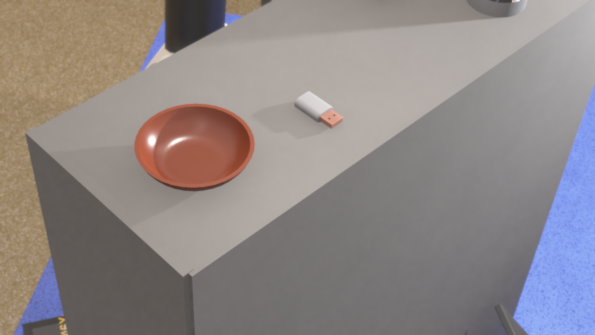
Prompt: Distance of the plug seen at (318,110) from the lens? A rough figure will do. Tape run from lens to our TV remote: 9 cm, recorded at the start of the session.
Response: 72 cm.

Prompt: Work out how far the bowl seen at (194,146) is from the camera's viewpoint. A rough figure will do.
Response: 69 cm.

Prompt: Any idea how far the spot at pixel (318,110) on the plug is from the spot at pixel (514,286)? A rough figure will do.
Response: 56 cm.

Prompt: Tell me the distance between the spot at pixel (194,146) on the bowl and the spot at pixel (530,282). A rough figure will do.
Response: 79 cm.

